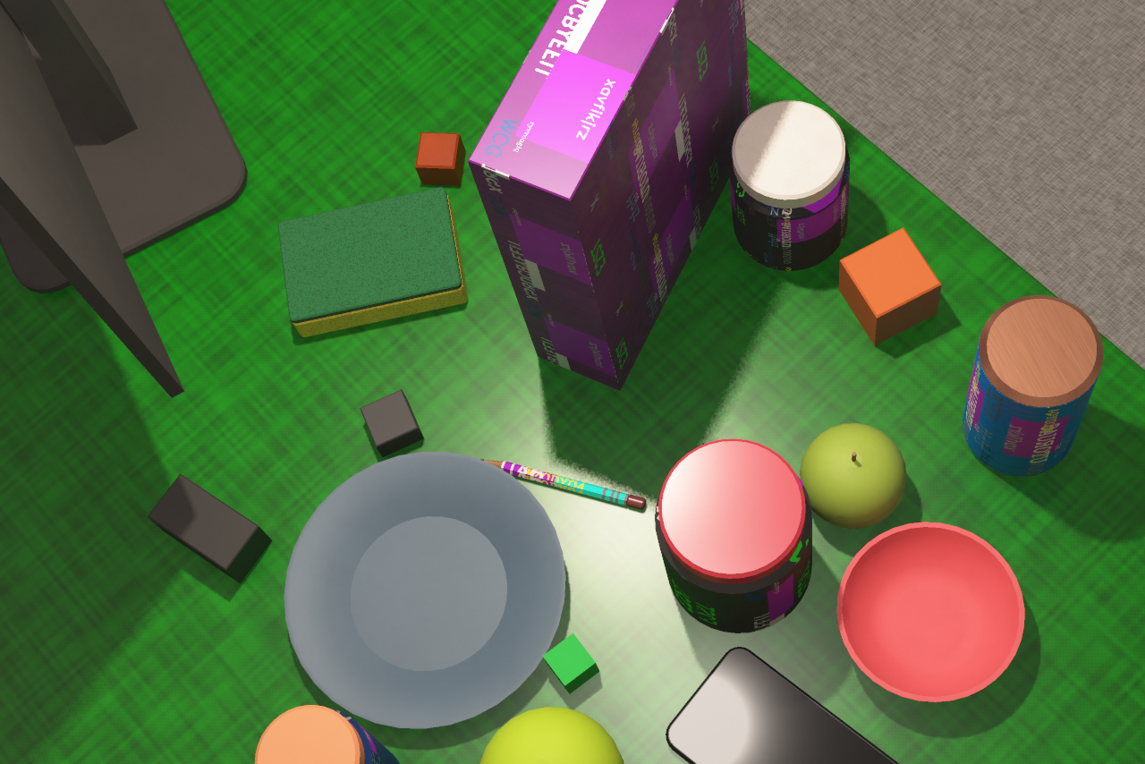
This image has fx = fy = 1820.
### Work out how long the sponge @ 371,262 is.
11.3 cm

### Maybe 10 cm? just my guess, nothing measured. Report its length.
11.3 cm

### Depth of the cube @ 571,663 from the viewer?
105.1 cm

